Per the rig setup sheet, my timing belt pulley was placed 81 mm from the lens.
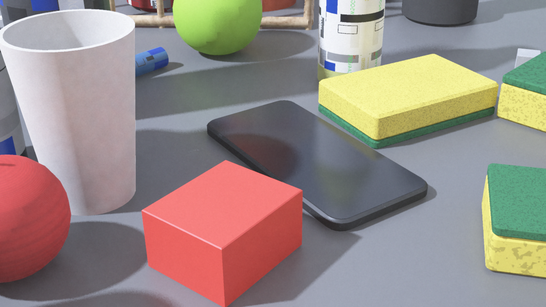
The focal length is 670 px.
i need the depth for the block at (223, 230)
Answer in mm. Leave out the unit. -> 317
